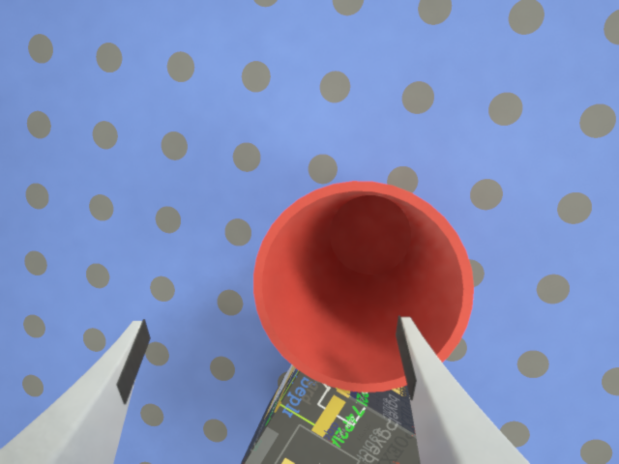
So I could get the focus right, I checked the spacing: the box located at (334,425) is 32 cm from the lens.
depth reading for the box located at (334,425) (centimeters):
32
